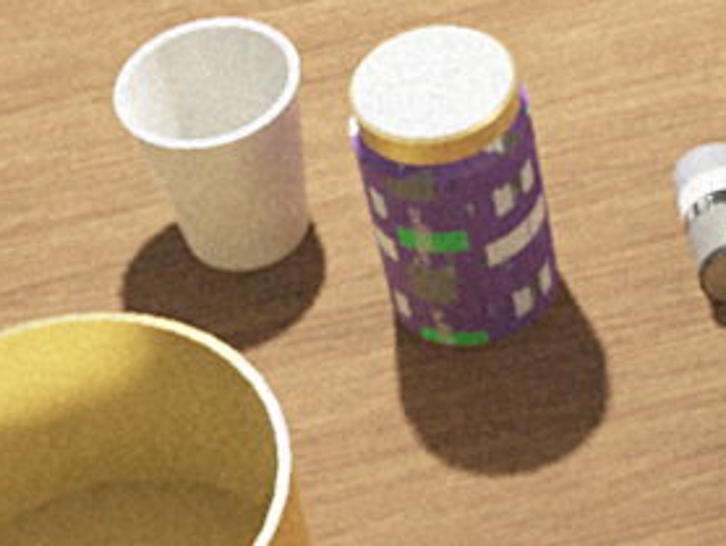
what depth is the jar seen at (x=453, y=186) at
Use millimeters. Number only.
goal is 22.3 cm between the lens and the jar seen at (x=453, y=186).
1057
